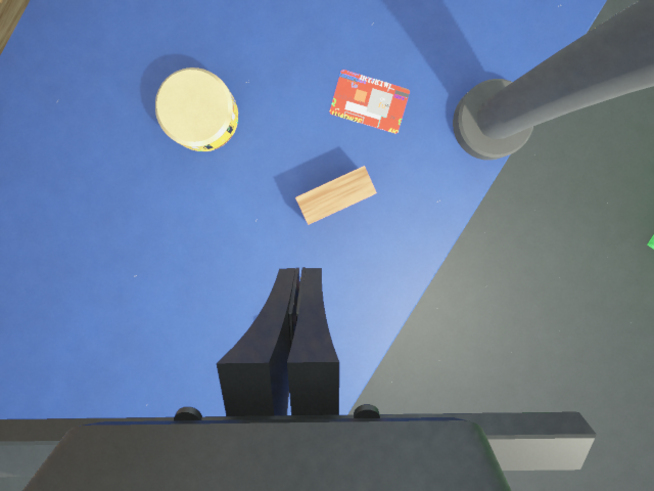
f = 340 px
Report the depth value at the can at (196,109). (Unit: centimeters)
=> 37.3
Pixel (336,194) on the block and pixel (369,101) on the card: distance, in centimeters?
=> 12.6
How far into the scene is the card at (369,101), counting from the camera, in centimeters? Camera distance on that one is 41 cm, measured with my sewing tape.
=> 41
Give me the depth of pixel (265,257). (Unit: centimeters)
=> 42.1
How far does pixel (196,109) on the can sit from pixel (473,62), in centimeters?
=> 32.8
